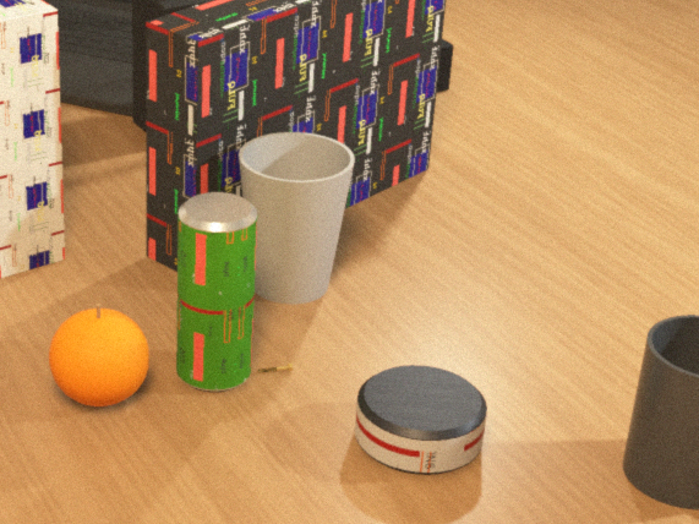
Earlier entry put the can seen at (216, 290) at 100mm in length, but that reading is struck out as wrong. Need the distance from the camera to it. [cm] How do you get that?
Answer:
Actual span ≈ 14.0 cm
Edges: (215, 392), (217, 192)
Span in the image = √((217 − 215)² + (392 − 192)²) = 200 px
Focal length ≈ 1570 px
Distance = focal length × actual span / span in the image = 1570 × 14.0 / 200 = 109.9 cm
